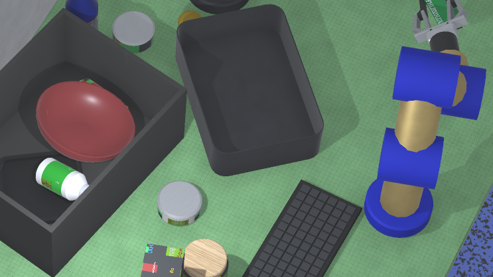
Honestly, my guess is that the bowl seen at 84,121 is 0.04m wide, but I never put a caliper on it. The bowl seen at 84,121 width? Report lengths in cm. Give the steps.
Depth ~ 388.0 cm
Endpoints: (50, 87), (117, 155)
Apparent size = sqrt((117 - 50)**2 + (155 - 87)**2) = 95 px
Focal length ~ 2060 px
Real size = depth * apparent size / focal length = 388.0 * 95 / 2060 = 17.9 cm
